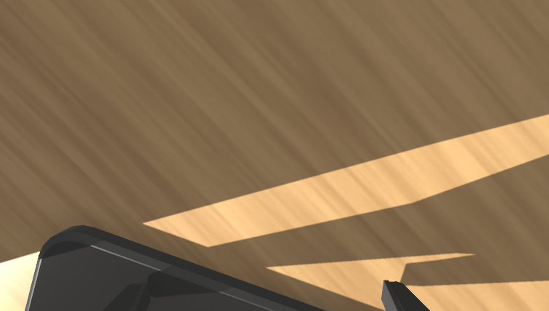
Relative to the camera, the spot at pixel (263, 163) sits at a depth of 10 cm.
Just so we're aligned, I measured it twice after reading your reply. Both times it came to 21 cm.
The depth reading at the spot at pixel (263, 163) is 21 cm.
